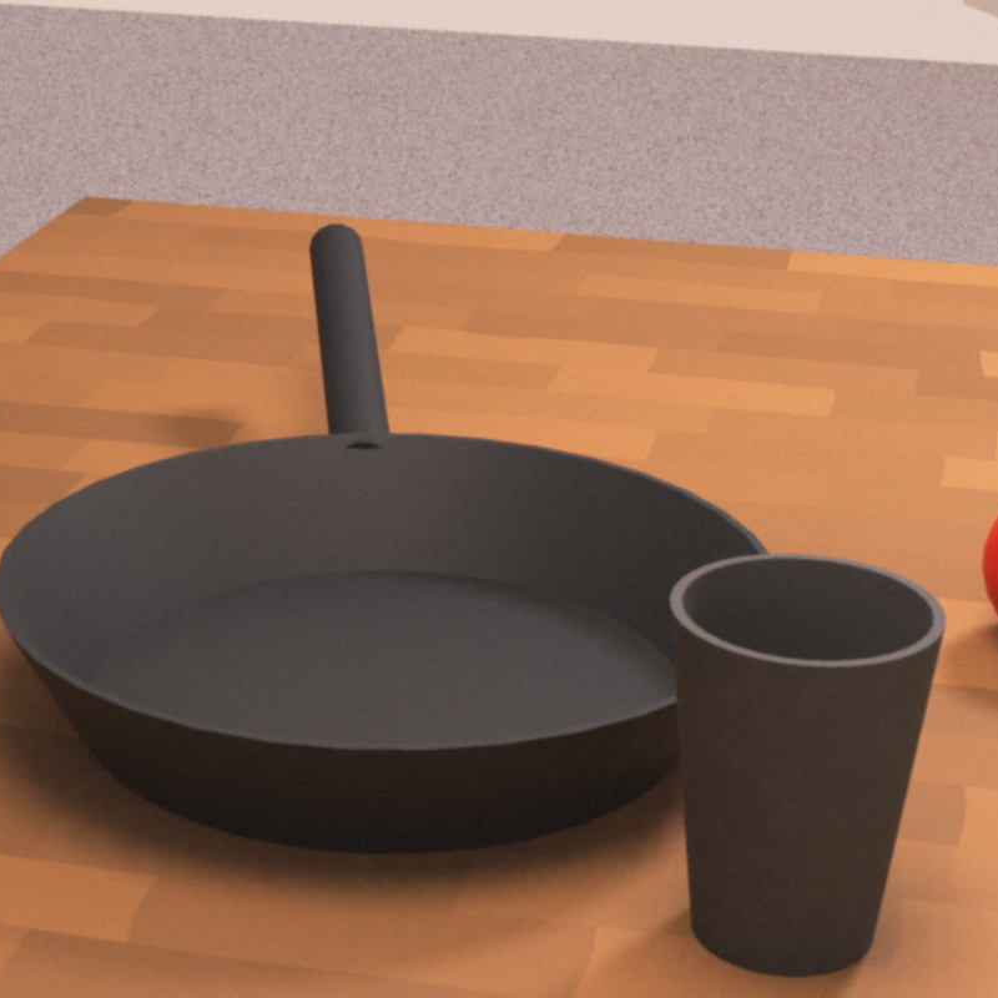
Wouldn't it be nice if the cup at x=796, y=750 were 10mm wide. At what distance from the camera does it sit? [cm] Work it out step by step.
Real size ≈ 5.8 cm
Endpoints: (678, 737), (907, 790)
Apparent size = √((907 - 678)² + (790 - 737)²) = 235 px
Focal length ≈ 2480 px
Depth = focal length × real size / apparent size = 2480 × 5.8 / 235 = 61.2 cm
